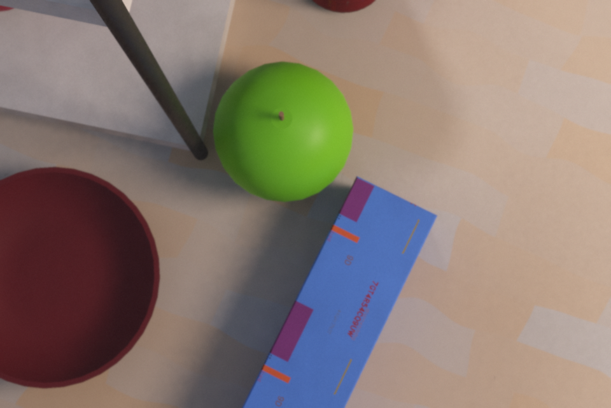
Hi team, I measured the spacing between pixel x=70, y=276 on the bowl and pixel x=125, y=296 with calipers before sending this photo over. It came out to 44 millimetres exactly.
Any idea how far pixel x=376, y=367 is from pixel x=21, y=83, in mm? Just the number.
337
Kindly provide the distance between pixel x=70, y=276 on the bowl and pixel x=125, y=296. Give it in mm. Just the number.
44
